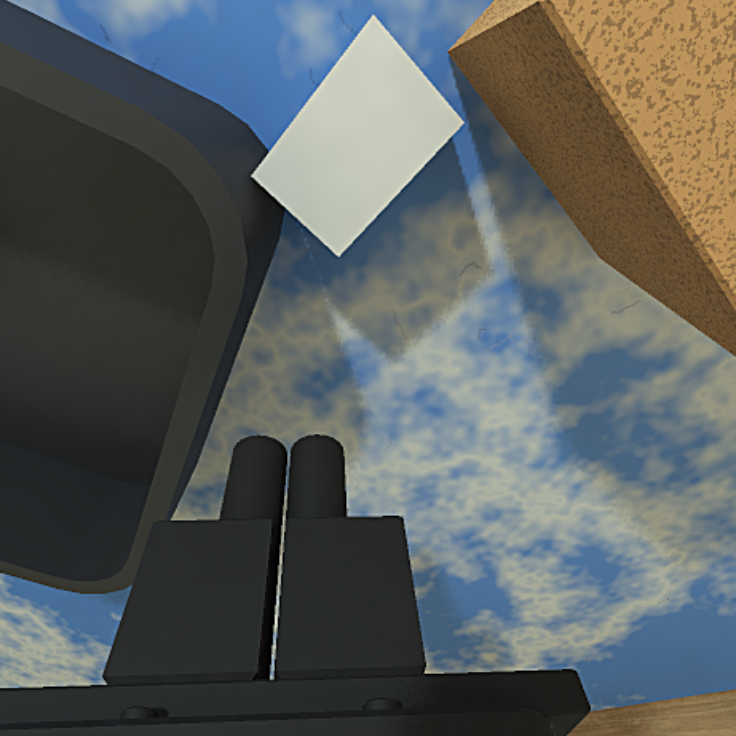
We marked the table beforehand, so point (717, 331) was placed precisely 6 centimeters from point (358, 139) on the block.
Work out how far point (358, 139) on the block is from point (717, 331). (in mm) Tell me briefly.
I'll go with the given 60 mm.
